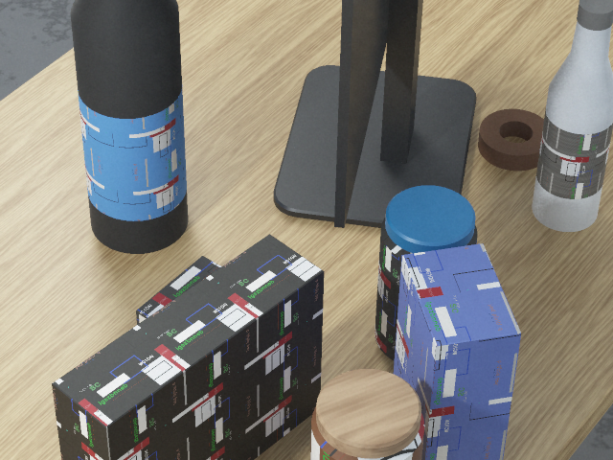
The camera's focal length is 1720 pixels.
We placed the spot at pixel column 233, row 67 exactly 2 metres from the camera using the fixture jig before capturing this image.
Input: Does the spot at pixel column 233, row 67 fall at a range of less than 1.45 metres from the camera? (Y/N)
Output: N.
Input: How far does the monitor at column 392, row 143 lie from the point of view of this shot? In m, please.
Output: Approximately 1.85 metres.
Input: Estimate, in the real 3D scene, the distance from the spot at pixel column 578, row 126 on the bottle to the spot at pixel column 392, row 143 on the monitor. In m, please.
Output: Approximately 0.23 metres.
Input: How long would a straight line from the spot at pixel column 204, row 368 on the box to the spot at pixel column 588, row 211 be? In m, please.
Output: Approximately 0.54 metres.
